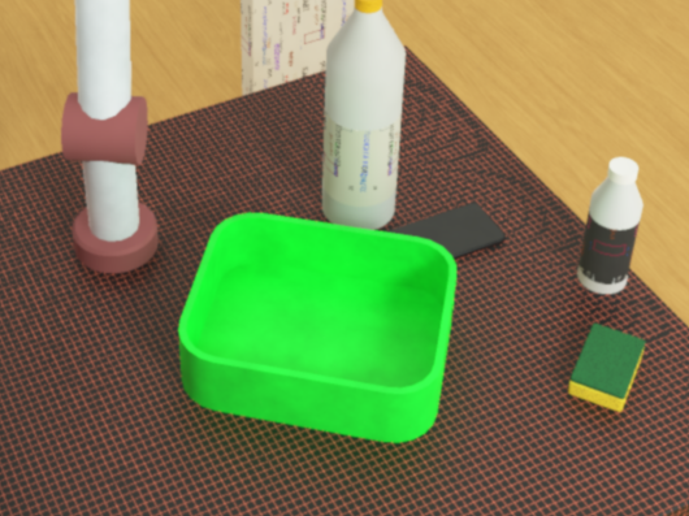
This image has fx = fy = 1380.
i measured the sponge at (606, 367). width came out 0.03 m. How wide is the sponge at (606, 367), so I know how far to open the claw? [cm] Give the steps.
Real span ≈ 3.0 cm (from the question)
There's nothing to calculate: the width is 3.0 cm.
